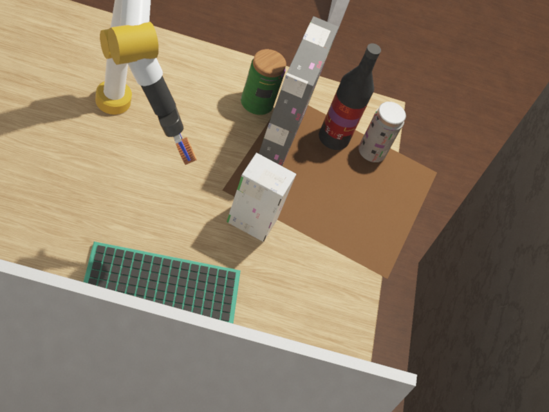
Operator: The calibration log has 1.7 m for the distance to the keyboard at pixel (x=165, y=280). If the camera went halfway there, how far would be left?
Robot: 0.85 m.
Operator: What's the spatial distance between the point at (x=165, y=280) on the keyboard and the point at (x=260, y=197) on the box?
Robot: Approximately 0.25 m.
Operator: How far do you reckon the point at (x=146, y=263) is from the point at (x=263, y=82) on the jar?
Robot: Approximately 0.5 m.
